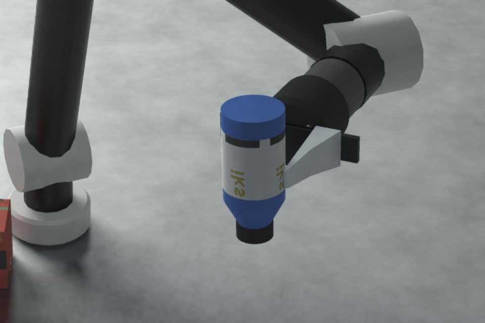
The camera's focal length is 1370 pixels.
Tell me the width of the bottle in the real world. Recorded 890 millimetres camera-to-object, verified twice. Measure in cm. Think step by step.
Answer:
Depth: about 89.0 cm, as given
Endpoints: (222, 169), (283, 169)
Apparent size = 283 - 222 = 61 px
Actual size = depth * apparent size / focal length = 89.0 * 61 / 1370 = 4.0 cm
